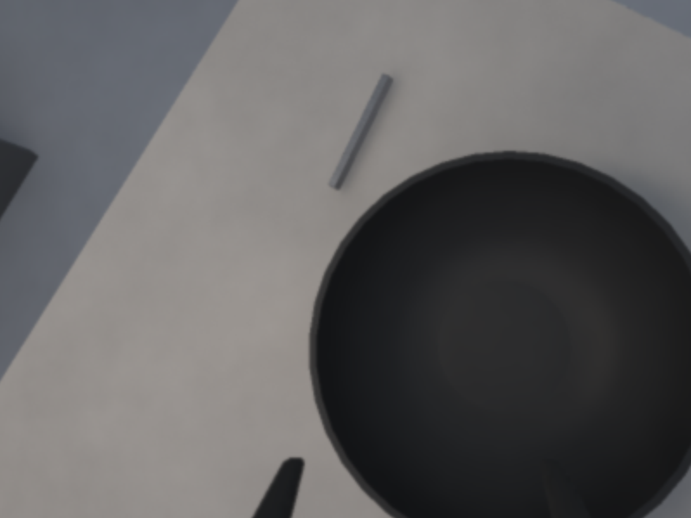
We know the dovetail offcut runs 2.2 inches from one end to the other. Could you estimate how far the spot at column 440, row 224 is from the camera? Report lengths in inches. About 8.3 inches
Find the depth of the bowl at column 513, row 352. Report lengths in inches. About 8.1 inches
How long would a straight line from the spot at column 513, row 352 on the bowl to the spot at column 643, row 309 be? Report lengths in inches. About 2.2 inches
